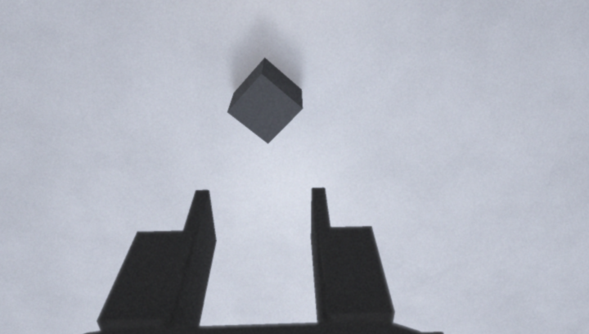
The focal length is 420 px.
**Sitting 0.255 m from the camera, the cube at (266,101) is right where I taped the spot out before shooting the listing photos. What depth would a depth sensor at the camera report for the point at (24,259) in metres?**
0.364 m.

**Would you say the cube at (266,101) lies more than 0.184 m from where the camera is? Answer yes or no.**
Yes.

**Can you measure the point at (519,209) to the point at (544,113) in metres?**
0.086 m.

